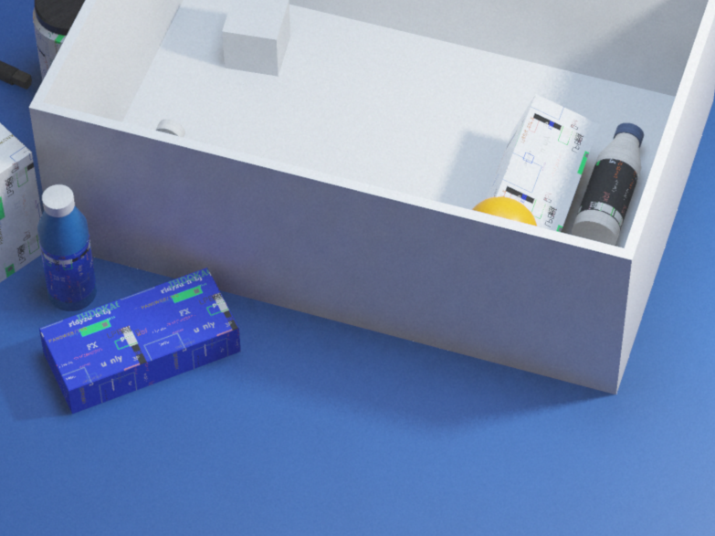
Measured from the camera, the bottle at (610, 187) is 2.8 metres away.
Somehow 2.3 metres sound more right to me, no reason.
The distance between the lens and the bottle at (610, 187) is 2.8 metres.
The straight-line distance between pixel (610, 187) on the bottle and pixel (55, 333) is 0.6 metres.
